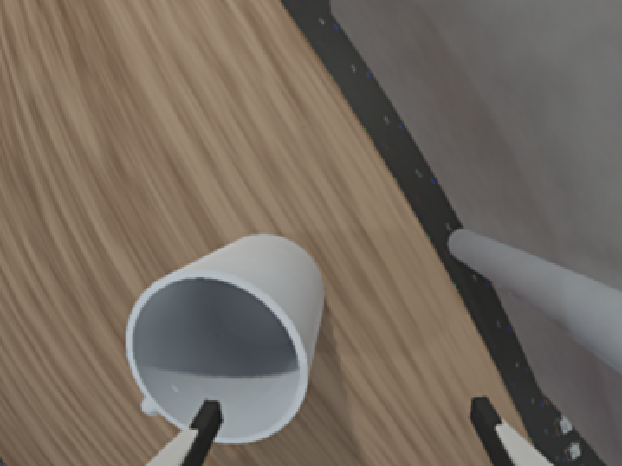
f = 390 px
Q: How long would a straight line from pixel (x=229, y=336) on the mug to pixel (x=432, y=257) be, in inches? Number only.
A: 5.4
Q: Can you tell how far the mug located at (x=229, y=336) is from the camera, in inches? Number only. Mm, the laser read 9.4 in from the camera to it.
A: 9.4
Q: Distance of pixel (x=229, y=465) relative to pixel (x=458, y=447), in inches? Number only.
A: 7.1
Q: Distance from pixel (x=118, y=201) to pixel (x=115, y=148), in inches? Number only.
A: 1.5
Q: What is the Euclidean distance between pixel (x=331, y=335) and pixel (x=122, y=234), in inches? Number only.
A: 6.3
